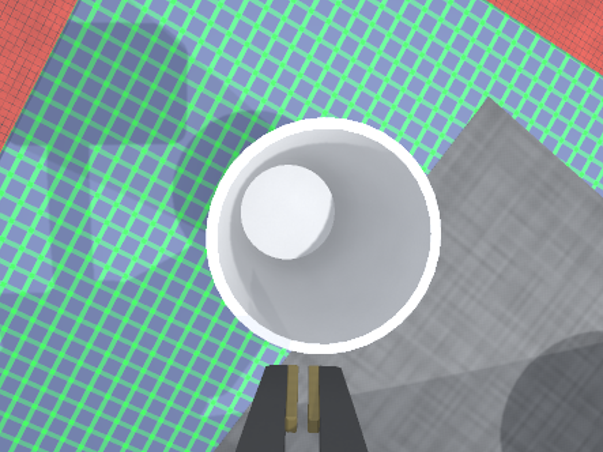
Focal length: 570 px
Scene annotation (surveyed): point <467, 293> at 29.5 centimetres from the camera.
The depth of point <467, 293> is 29.5 centimetres.
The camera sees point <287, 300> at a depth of 21.7 centimetres.
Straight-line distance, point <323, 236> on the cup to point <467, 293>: 8.3 centimetres.
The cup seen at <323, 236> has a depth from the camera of 27.6 centimetres.
